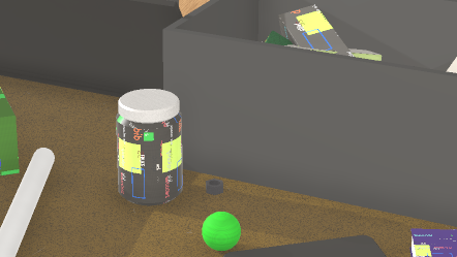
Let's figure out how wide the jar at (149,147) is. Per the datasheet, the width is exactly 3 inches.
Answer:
3 inches
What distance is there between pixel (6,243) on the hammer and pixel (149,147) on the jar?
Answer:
8 inches
